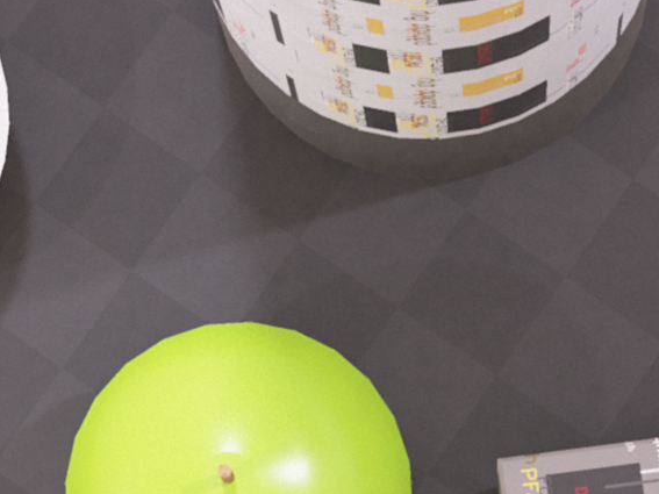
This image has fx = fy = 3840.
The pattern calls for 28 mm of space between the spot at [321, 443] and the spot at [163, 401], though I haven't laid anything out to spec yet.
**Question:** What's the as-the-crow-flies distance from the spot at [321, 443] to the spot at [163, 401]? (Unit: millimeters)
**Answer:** About 30 mm

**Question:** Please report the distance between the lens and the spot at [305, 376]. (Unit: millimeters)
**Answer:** About 708 mm

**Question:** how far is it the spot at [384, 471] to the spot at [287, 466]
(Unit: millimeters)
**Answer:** About 21 mm

